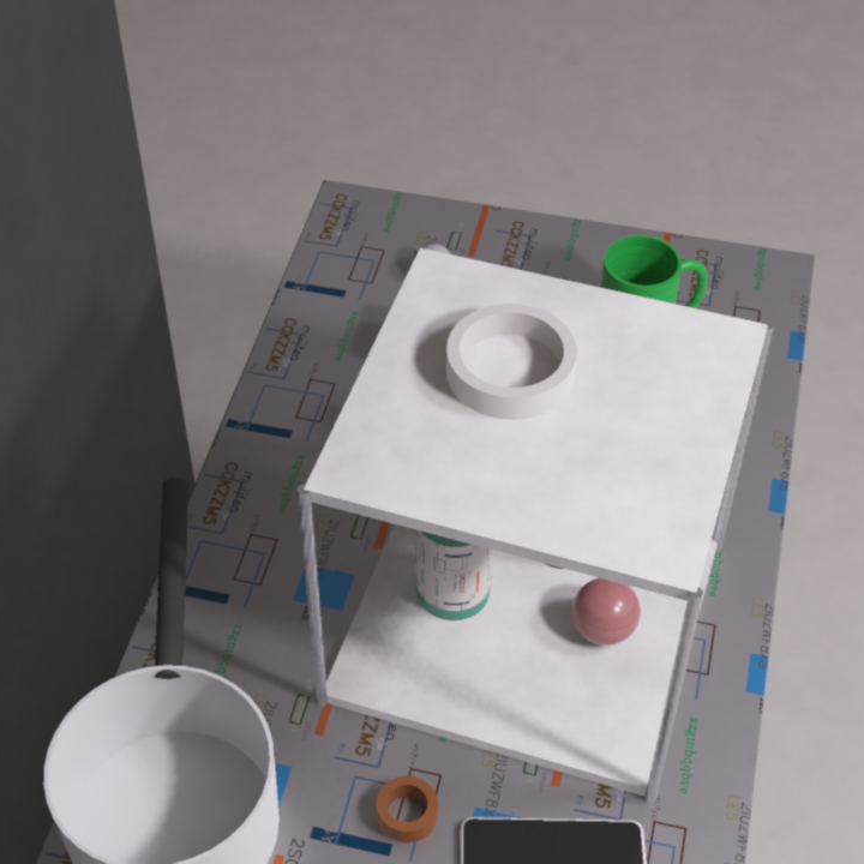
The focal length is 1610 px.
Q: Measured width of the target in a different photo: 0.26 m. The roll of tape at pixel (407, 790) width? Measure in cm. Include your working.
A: Depth ≈ 124.8 cm
Edges: (377, 808), (437, 808)
Apparent size = 437 - 377 = 60 px
Physical size = depth × apparent size / focal length = 124.8 × 60 / 1610 = 4.7 cm
